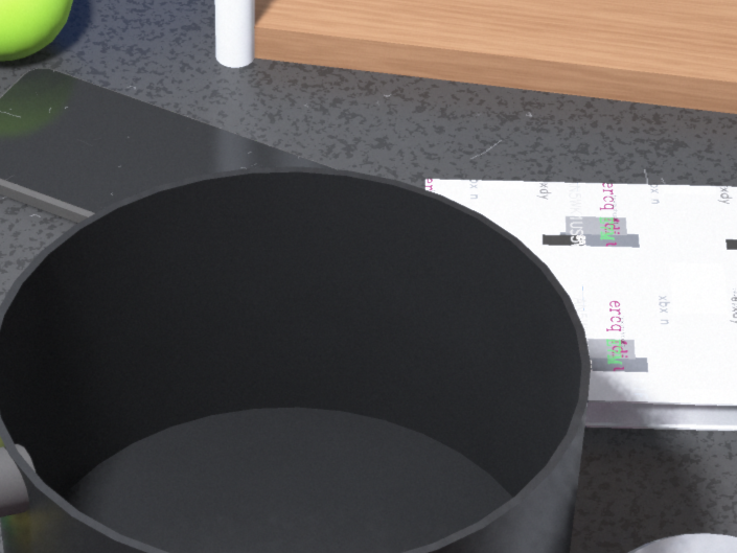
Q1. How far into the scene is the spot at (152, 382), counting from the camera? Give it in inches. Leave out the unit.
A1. 46.5

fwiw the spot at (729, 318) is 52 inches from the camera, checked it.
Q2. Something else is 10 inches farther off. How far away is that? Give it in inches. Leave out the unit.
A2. 62

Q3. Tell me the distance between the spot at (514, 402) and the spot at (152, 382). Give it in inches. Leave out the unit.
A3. 5.7

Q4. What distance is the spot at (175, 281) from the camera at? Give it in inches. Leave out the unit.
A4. 48.7

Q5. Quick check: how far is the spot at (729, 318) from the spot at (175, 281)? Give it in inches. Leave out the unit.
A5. 9.4

